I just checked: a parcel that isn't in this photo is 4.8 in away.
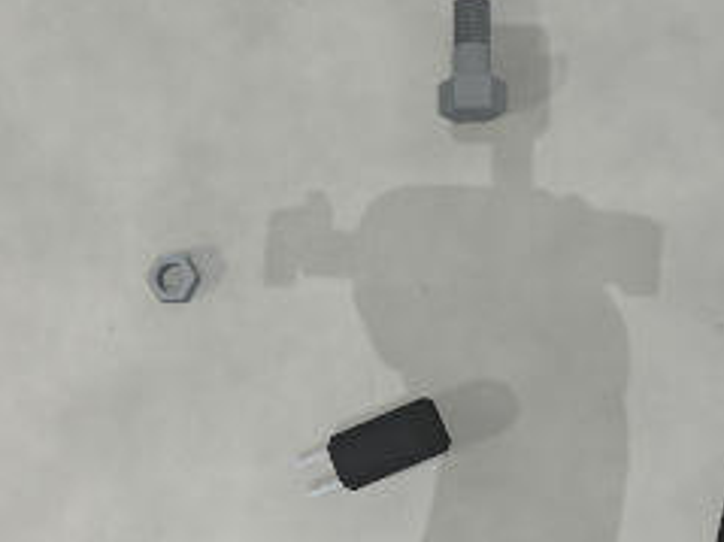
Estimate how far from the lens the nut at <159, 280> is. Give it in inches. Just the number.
15.7

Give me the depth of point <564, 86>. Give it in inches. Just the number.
15.9

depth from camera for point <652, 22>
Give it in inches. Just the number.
15.9

